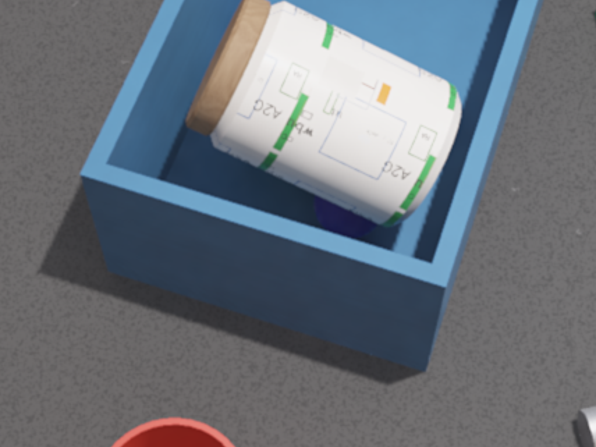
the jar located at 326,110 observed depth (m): 0.694
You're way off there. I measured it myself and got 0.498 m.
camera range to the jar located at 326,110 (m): 0.498
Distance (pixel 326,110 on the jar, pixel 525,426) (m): 0.16
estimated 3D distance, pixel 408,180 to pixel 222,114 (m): 0.074
